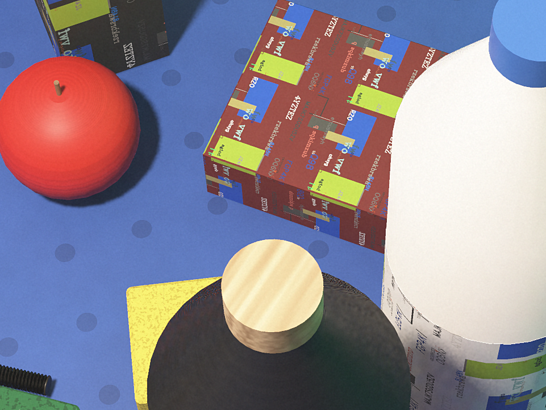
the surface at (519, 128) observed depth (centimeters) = 58
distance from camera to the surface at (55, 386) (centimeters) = 84
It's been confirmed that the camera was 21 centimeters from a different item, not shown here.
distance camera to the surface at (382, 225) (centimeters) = 84
